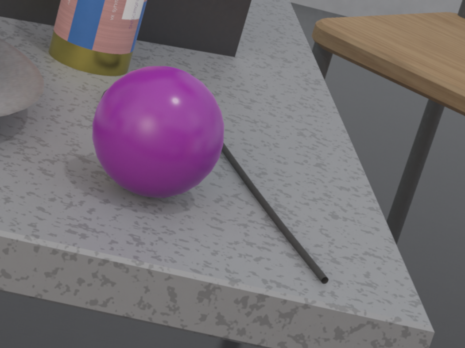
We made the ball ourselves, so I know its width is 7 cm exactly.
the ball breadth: 7 cm
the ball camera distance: 76.3 cm
